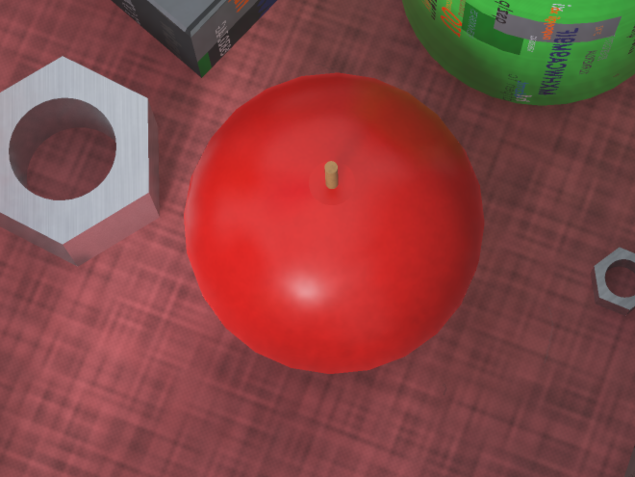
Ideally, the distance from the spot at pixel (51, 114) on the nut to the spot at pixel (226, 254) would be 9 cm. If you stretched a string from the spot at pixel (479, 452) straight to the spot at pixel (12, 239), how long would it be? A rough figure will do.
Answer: approximately 12 cm
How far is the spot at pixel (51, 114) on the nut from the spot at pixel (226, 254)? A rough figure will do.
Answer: approximately 7 cm
